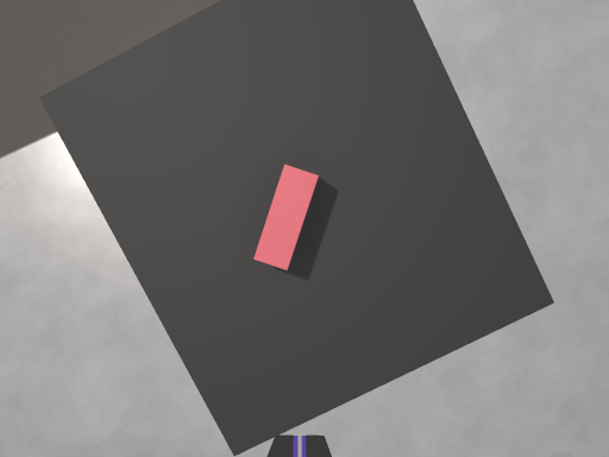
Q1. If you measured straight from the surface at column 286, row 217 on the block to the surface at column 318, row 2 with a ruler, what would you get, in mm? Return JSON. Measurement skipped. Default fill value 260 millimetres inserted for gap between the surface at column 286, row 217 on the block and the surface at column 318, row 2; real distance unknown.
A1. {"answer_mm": 192}

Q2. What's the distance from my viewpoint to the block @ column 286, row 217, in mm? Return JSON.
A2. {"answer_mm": 384}

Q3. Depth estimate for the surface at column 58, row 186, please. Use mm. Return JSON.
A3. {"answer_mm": 427}

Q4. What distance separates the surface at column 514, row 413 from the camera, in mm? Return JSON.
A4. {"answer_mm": 442}

